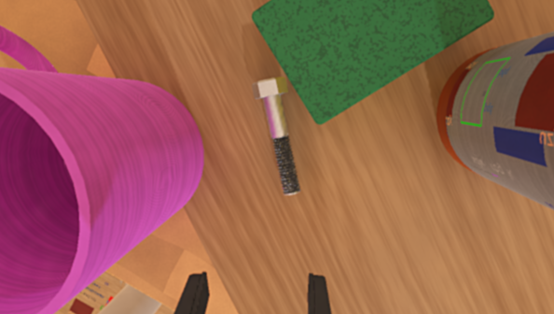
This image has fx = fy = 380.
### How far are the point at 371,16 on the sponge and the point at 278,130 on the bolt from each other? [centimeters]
The Euclidean distance from the point at 371,16 on the sponge to the point at 278,130 on the bolt measures 7 centimeters.

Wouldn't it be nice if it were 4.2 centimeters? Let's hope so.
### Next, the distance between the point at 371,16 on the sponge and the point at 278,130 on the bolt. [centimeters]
The straight-line distance between the point at 371,16 on the sponge and the point at 278,130 on the bolt is 7 centimeters.

